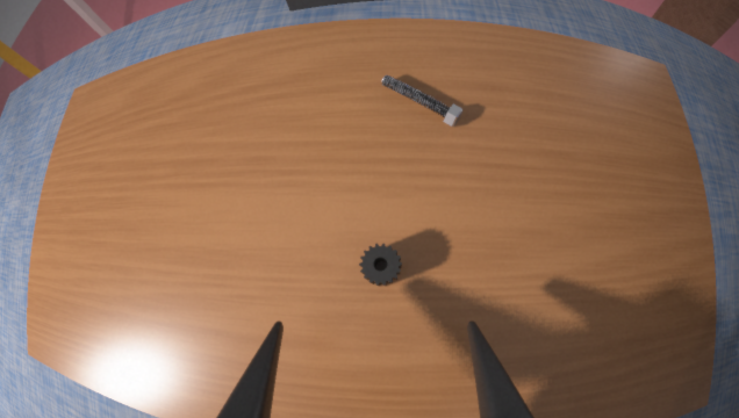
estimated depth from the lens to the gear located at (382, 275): 154 millimetres.
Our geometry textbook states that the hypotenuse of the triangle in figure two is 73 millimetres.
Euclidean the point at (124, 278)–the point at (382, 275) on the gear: 186 millimetres.
